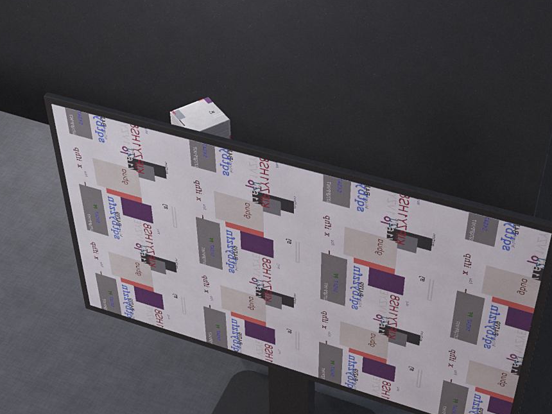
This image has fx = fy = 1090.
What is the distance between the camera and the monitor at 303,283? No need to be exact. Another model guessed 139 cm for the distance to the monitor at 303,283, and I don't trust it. 124 cm.
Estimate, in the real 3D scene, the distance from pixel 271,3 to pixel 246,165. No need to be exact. 93 cm.
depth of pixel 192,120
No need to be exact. 168 cm.
